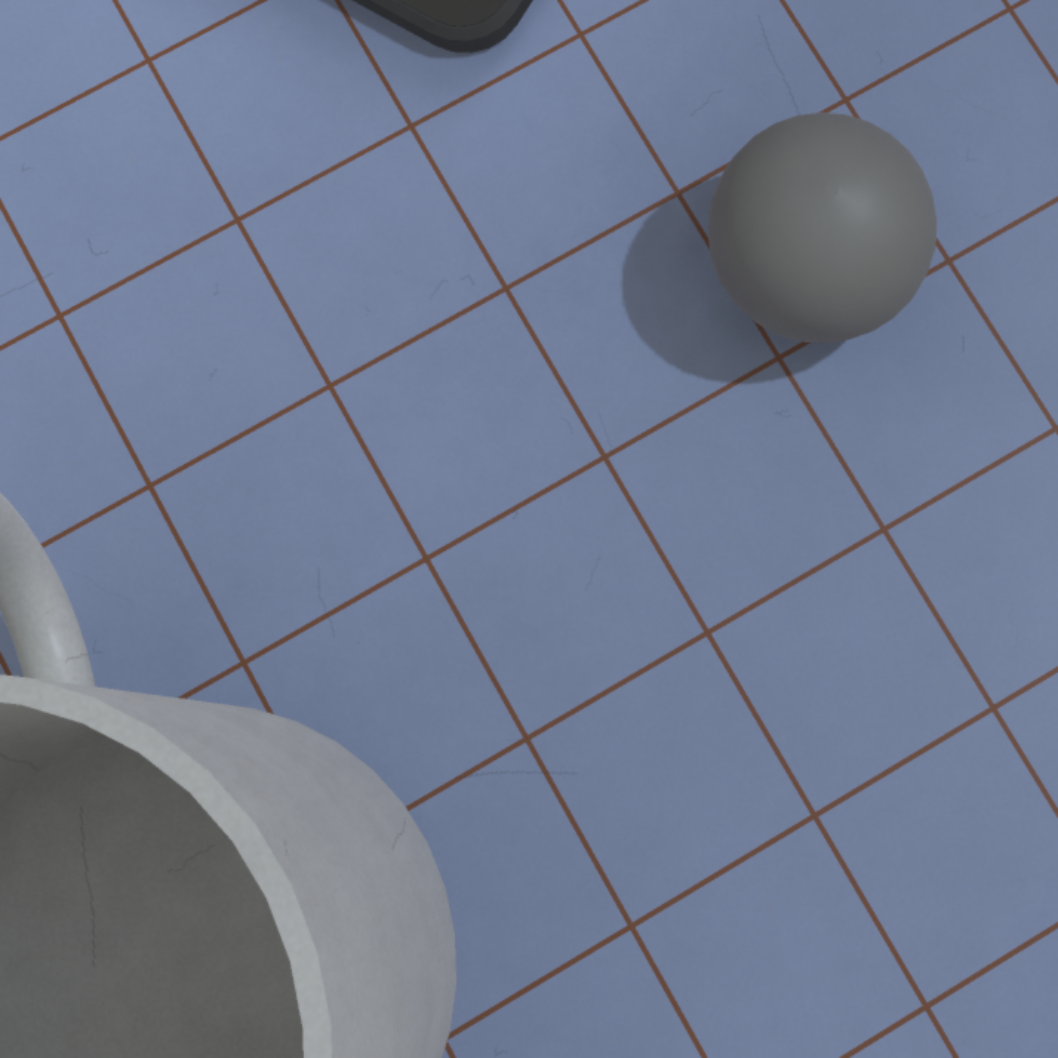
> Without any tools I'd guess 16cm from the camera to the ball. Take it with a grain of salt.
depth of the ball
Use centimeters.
24.7
